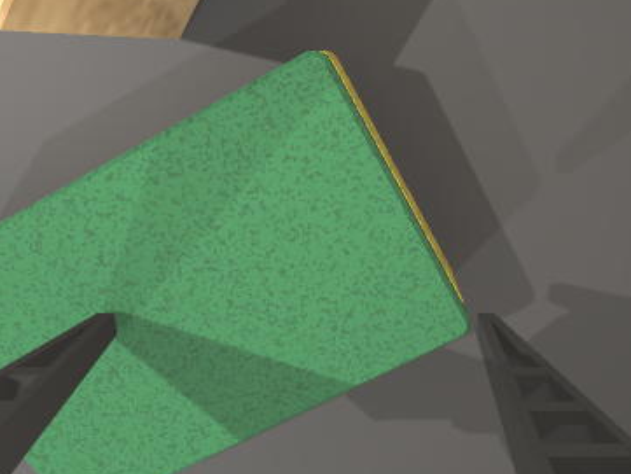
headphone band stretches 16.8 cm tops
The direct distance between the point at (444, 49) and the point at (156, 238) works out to 7.4 cm.
